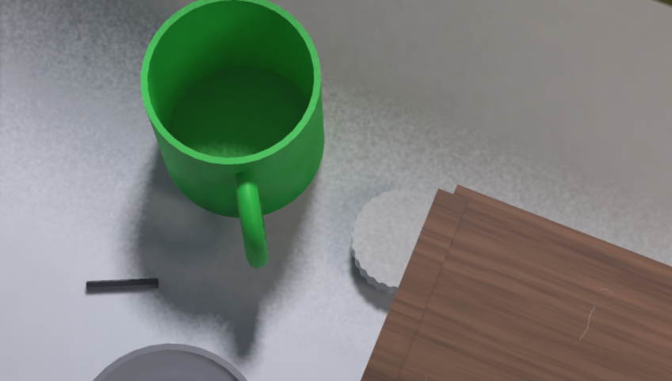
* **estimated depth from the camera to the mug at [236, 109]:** 87.2 cm
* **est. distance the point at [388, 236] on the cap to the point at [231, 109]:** 10.3 cm
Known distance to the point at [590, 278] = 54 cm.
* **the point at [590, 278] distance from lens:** 54 cm
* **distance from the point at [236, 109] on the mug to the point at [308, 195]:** 5.7 cm
